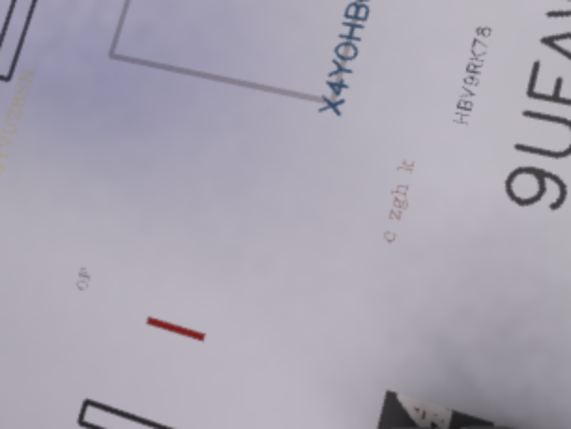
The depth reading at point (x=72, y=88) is 185 mm.
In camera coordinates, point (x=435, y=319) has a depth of 143 mm.
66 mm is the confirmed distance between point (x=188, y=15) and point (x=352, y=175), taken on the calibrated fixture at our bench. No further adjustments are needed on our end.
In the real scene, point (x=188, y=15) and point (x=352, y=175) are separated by 66 mm, point to point.
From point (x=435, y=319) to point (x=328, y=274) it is 28 mm.
